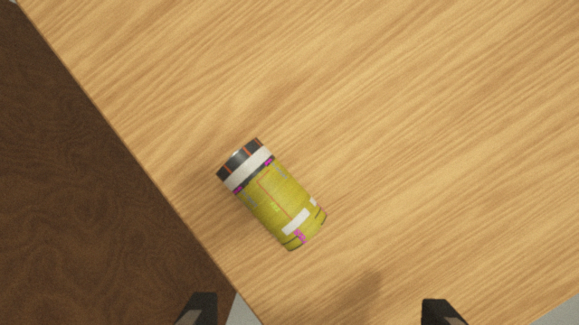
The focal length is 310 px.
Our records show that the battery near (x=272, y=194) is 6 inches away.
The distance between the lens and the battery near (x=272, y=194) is 6 inches.
